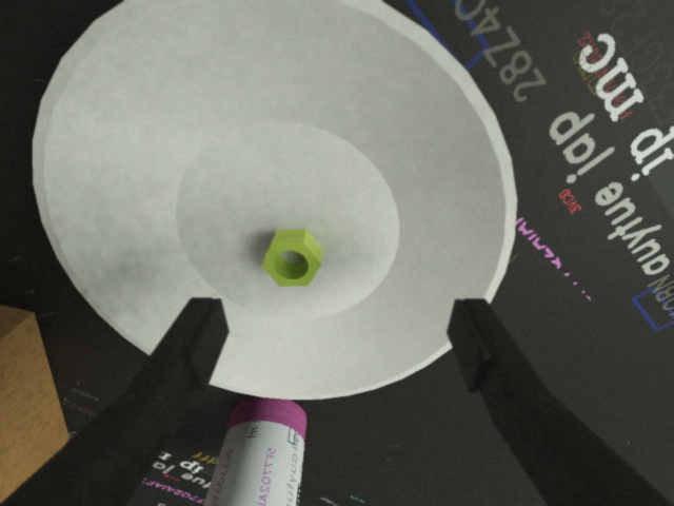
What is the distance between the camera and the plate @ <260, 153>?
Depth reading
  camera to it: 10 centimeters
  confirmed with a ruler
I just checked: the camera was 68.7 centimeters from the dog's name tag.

The depth is 10 centimeters.

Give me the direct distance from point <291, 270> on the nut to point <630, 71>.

It comes to 12 centimeters.

